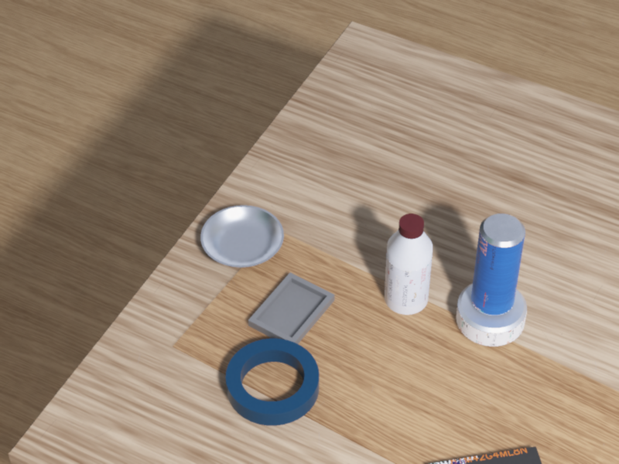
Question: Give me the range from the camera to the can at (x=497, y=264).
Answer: 5.5 feet

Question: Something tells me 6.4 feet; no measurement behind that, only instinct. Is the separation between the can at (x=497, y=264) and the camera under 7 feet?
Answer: yes

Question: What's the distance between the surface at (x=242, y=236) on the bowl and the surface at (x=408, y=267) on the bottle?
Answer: 0.9 feet

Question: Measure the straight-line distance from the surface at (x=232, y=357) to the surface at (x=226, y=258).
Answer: 0.6 feet

